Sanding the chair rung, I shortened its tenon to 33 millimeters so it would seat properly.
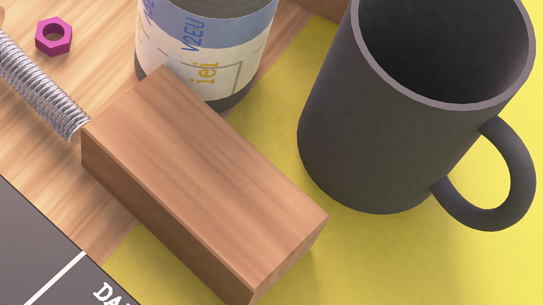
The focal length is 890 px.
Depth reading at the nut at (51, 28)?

Its depth is about 429 millimeters.

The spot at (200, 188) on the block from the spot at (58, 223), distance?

They're about 70 millimeters apart.

